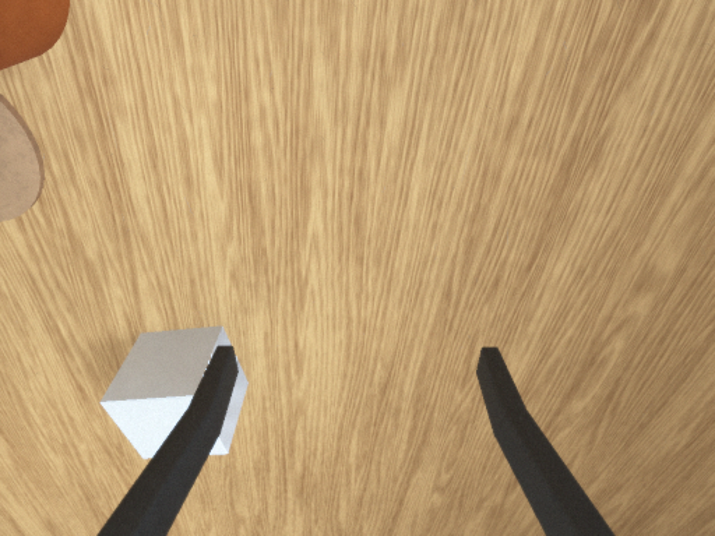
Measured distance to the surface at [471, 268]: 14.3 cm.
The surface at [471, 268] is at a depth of 14.3 cm.
